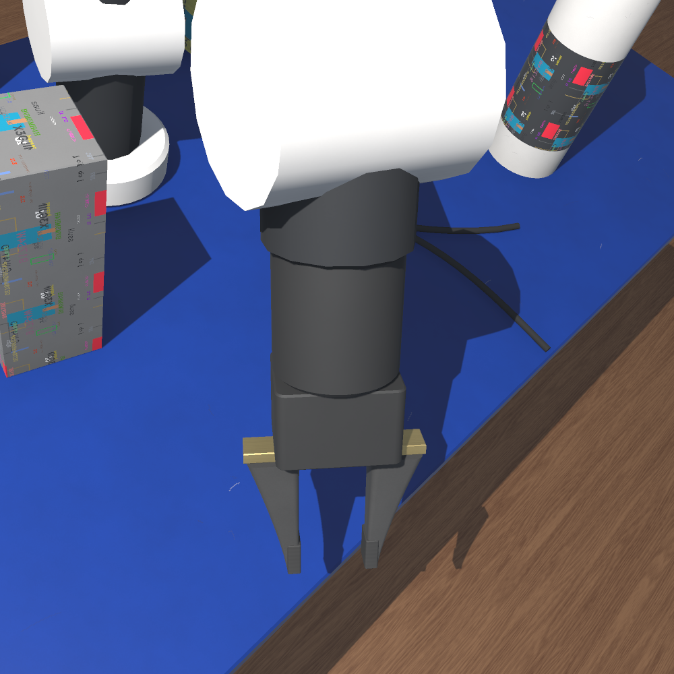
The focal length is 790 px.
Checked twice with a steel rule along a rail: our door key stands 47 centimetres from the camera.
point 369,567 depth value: 44.9 centimetres
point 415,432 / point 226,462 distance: 21.4 centimetres
